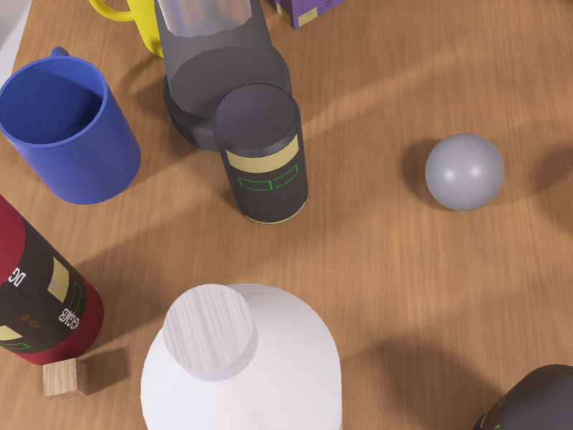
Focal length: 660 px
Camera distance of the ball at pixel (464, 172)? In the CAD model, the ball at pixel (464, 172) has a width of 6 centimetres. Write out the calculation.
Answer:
Real size = 6.0 cm, as given
Edge pixels: (425, 172), (503, 172)
Size in the image = 503 − 425 = 78 px
Distance from the camera = focal length × real size / size in the image = 660 × 6.0 / 78 = 50.8 cm
